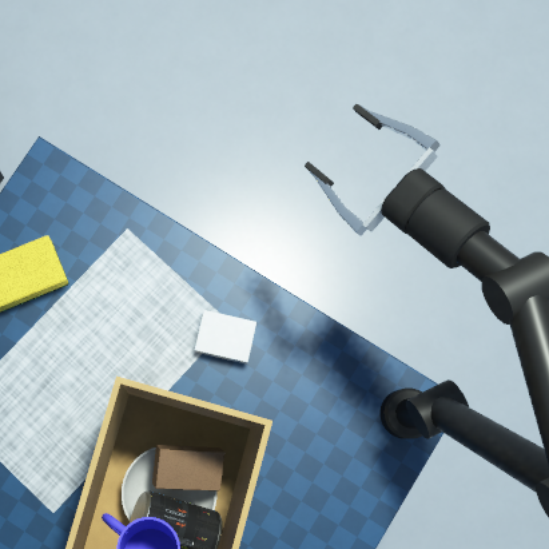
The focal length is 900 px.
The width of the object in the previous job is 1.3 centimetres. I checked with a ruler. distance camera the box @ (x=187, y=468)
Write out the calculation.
Physical span ~ 6.0 cm
Endpoints: (187, 489), (189, 447)
Span in the image = sqrt((189 - 187)**2 + (489 - 447)**2) = 42 px
Depth = focal length * physical span / span in the image = 900 * 6.0 / 42 = 128.6 cm
